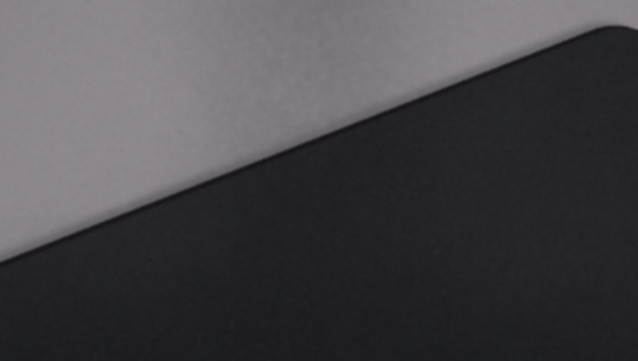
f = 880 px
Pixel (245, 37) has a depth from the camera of 0.18 m.
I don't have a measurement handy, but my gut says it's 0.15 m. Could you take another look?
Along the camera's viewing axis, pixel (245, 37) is 0.18 m out.
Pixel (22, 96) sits 0.18 m from the camera.
